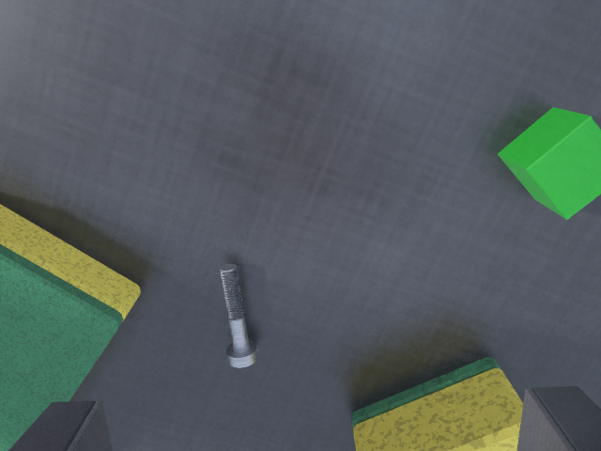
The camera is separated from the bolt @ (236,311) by 16.6cm.
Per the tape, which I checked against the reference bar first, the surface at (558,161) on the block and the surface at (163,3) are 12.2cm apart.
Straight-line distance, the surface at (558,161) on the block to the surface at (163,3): 12.2cm.
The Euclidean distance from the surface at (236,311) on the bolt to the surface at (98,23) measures 10cm.
